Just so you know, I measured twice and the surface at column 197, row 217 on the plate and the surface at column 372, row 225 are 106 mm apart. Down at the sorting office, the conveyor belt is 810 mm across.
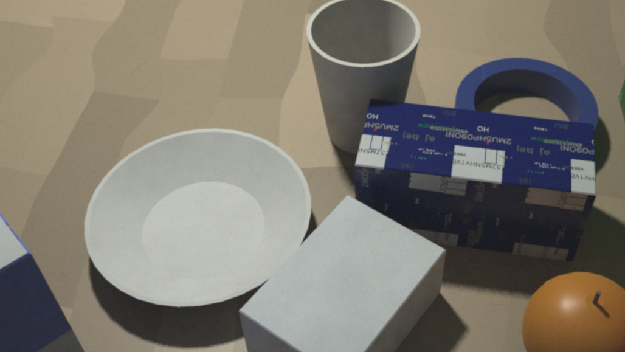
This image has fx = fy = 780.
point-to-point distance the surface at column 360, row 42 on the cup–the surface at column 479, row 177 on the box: 126 mm.
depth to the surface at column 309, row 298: 356 mm.
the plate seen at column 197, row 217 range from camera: 434 mm.
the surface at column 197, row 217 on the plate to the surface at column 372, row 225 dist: 106 mm.
